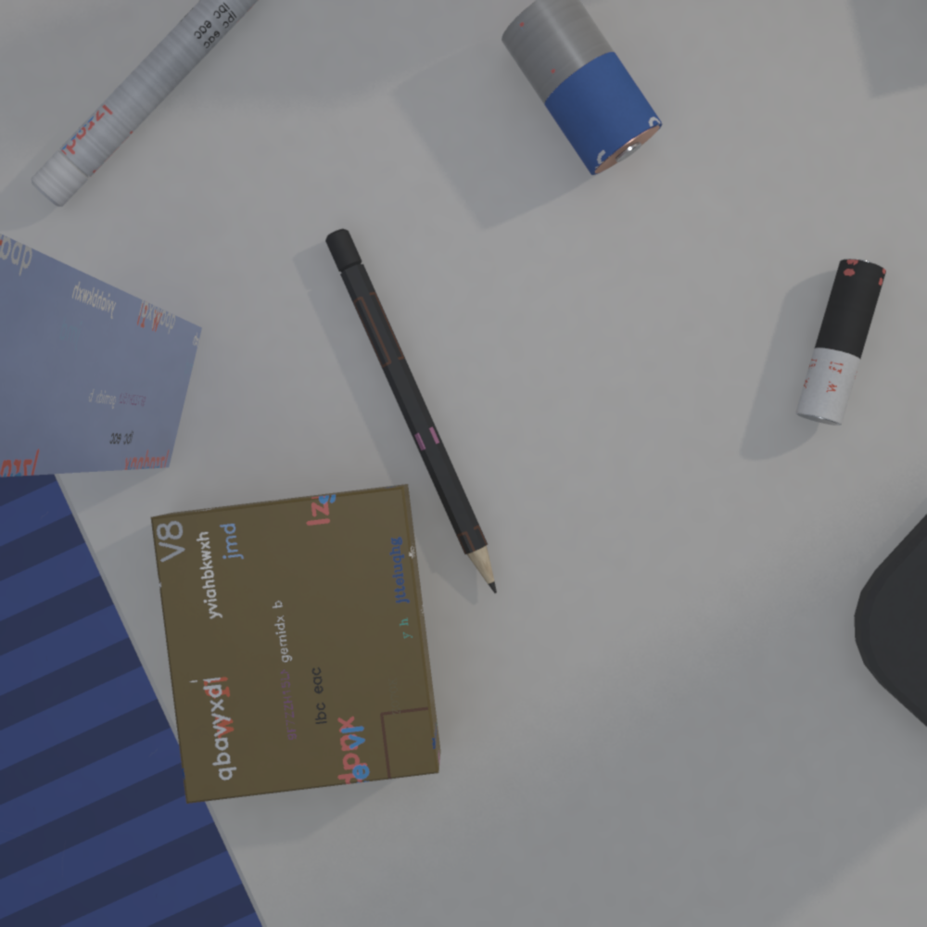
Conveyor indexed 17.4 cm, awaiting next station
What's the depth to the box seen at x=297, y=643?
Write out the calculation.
True span: about 7.6 cm
Endpoints: (168, 659), (424, 628)
Span in the image = sqrt((424 - 168)^2 + (659 - 628)^2) = 258 px
Focal length: about 1160 px
Distance = focal length * true span / span in the image = 1160 * 7.6 / 258 = 34.2 cm
